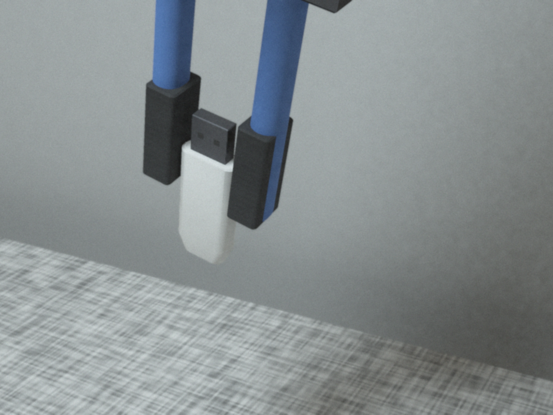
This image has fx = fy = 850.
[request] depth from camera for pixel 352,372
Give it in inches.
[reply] 16.7 in
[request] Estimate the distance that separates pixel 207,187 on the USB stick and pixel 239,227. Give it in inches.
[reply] 11.8 in
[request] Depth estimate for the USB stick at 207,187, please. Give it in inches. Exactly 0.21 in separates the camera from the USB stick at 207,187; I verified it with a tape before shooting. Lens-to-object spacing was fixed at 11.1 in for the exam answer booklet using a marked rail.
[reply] I think there's been a mix-up: it looks like 9.5 in, not 0.21 in.
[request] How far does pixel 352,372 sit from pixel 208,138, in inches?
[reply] 8.7 in
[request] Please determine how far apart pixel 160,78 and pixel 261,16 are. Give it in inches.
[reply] 10.2 in
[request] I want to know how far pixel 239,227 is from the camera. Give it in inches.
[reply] 21.3 in
